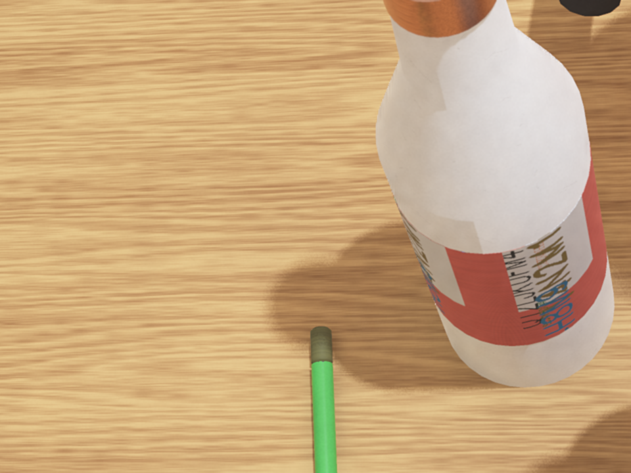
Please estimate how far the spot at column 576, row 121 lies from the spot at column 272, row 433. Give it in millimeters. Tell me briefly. Looks like 189 mm.
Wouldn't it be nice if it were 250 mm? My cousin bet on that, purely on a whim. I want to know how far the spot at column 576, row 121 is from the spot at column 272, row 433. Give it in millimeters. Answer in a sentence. It comes to 189 mm.
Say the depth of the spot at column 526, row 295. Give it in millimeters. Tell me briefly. Looks like 584 mm.
